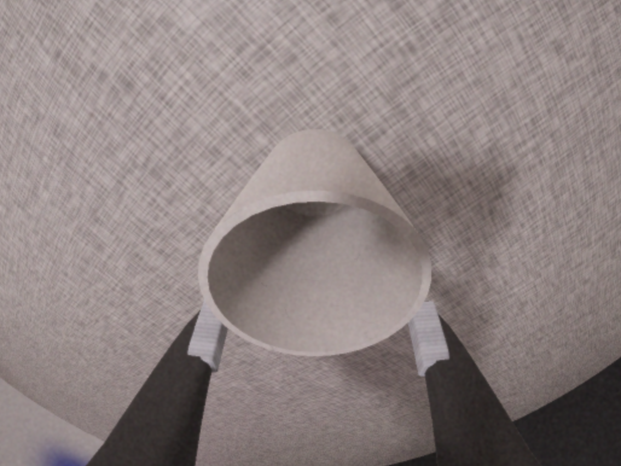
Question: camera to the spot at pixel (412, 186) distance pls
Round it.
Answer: roughly 16 cm

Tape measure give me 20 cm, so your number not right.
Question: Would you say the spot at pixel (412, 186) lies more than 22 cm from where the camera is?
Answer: no

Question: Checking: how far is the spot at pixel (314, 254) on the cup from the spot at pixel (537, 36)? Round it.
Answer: roughly 20 cm

